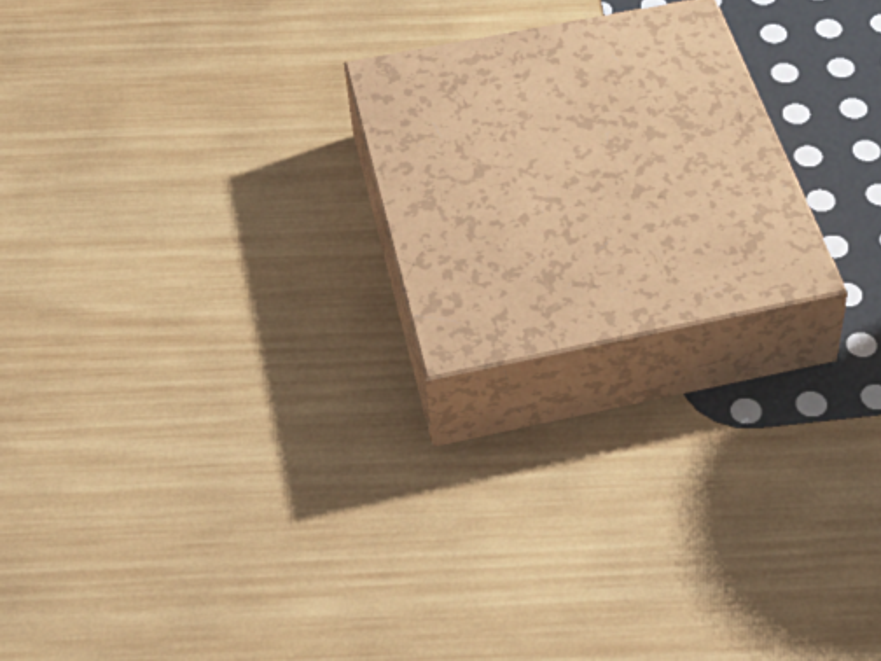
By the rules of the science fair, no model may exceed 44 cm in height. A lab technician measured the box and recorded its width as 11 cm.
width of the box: 11 cm
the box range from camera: 50 cm
